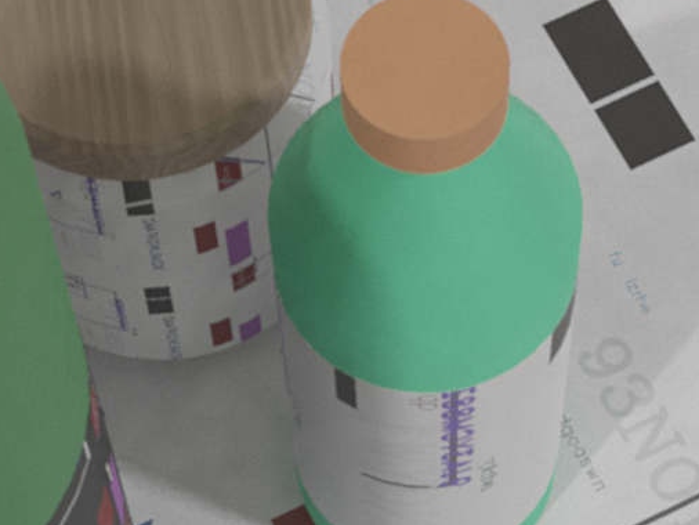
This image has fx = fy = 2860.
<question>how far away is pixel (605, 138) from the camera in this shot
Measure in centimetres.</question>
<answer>71 cm.</answer>
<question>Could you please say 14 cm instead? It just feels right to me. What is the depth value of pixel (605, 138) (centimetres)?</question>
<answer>71 cm.</answer>
